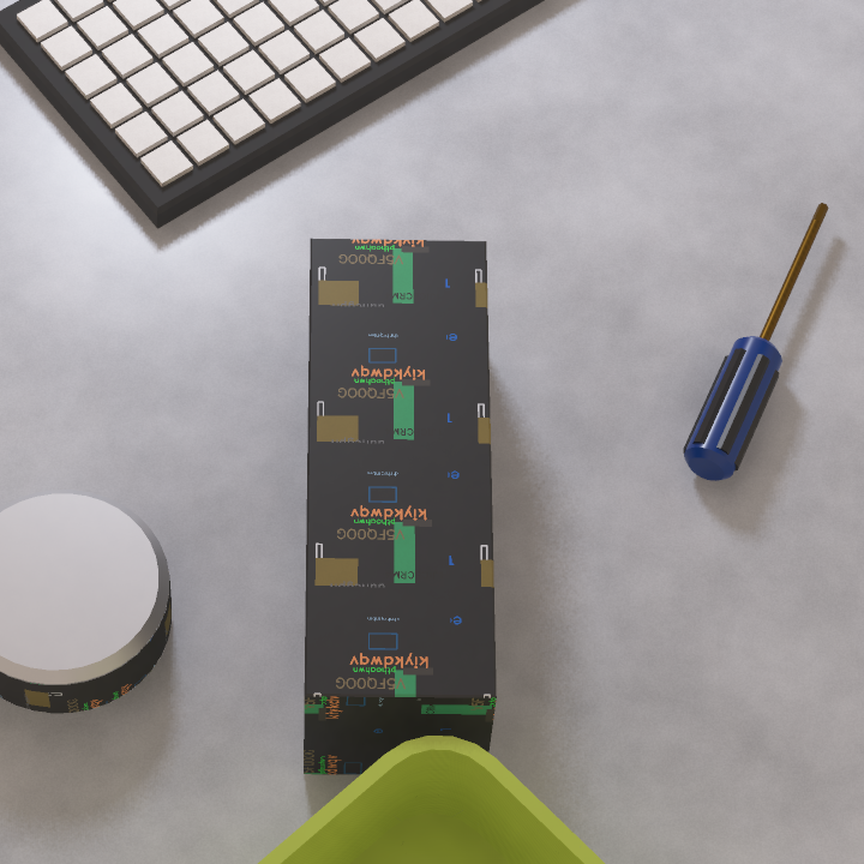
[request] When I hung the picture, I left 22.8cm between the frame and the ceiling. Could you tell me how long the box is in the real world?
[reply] Around 20.7cm.
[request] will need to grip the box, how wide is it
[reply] Around 7cm.
